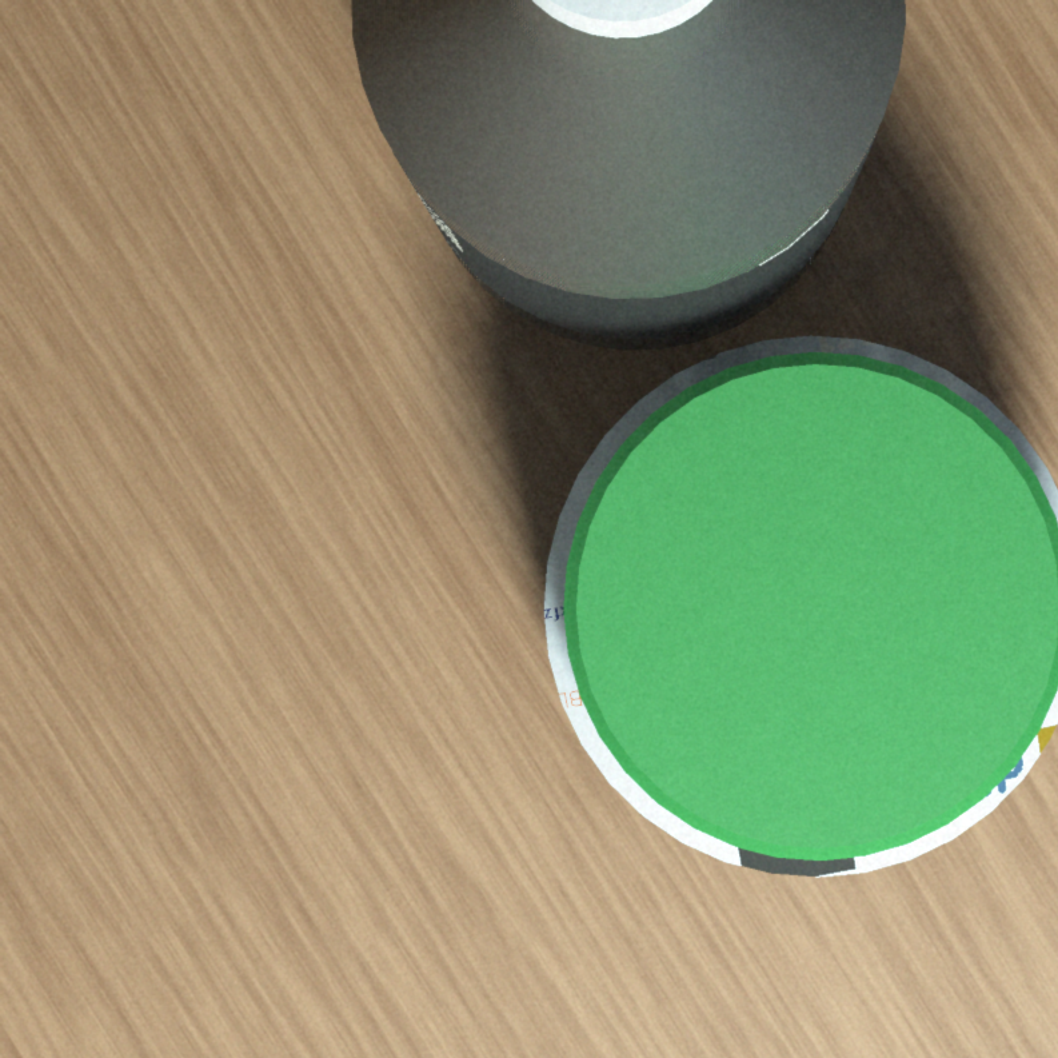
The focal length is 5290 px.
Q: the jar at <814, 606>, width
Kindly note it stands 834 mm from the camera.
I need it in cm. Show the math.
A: Depth ≈ 83.4 cm (as stated)
Edges: (620, 421), (1008, 791)
Size in the image = √((1008 − 620)² + (791 − 421)²) = 536 px
True size = depth × size in the image / focal length = 83.4 × 536 / 5290 = 8.5 cm
